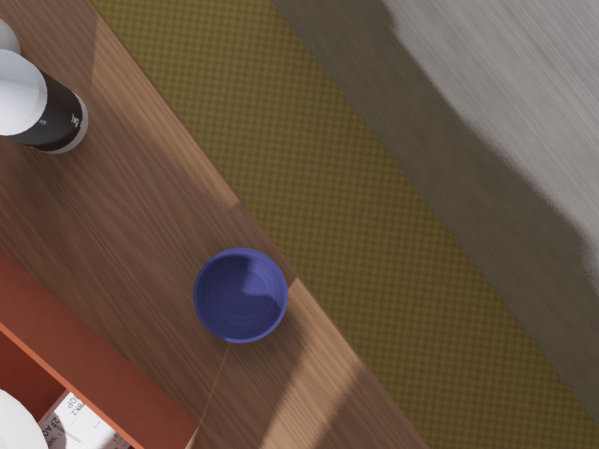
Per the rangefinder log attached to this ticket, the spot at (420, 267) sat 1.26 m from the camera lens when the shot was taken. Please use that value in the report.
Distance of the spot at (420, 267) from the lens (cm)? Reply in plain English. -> Along the camera's viewing axis, the spot at (420, 267) is 126 centimetres out.
